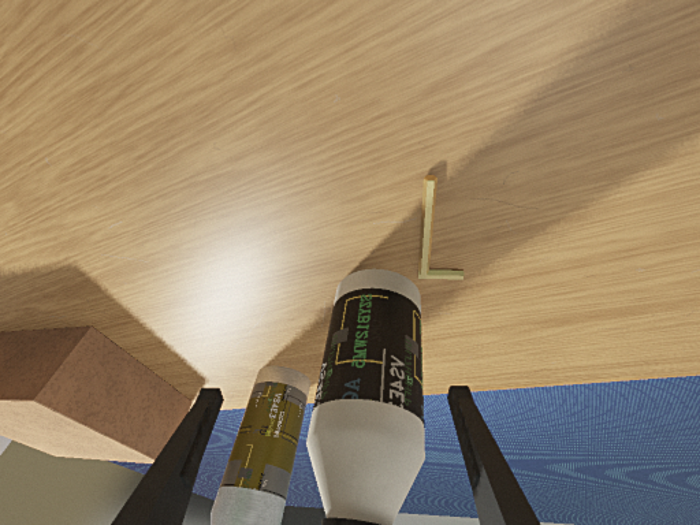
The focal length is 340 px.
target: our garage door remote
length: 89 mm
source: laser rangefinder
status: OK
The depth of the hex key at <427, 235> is 171 mm.
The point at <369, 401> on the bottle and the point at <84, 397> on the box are 273 mm apart.
